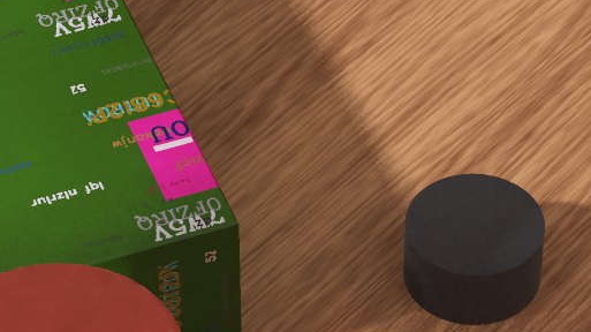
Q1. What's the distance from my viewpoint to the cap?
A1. 989 mm.

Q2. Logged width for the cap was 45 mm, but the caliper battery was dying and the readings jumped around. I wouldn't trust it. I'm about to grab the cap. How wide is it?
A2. 43 mm.

